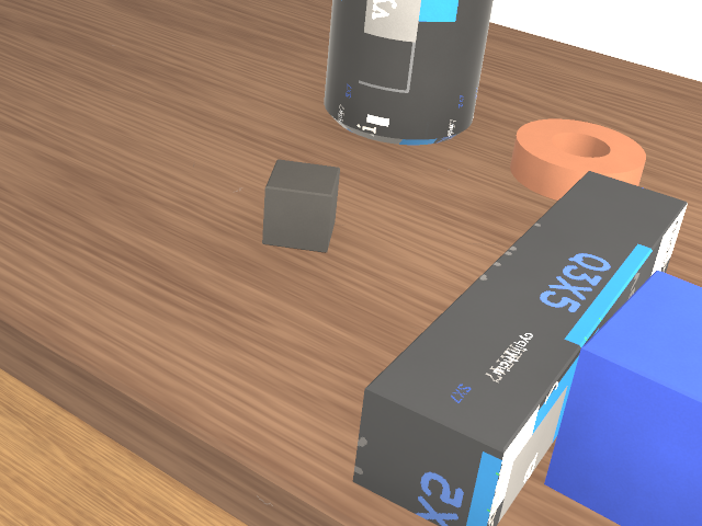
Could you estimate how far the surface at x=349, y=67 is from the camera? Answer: about 0.523 m
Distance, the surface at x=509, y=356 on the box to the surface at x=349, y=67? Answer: about 0.263 m
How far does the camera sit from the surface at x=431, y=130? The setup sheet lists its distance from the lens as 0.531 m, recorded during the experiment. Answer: 0.531 m
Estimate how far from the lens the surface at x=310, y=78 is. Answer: about 0.615 m
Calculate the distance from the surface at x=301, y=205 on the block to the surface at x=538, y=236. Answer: about 0.105 m
